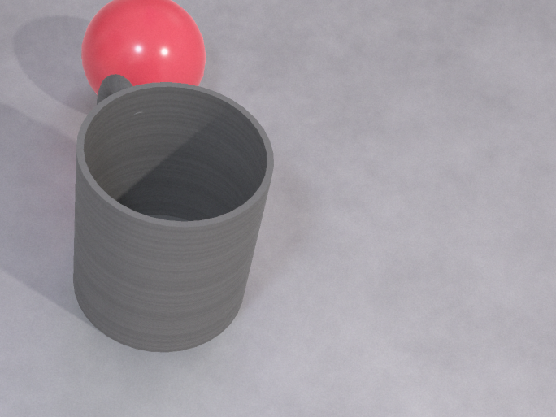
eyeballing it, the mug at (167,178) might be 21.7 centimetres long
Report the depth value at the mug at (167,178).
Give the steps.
Physical span ≈ 12.5 cm
Edges: (130, 346), (191, 84)
Span in pixels = √((191 - 130)² + (346 - 84)²) = 269 px
Focal length ≈ 1070 px
Distance from the camera = focal length · physical span / span in pixels = 1070 · 12.5 / 269 = 49.7 cm
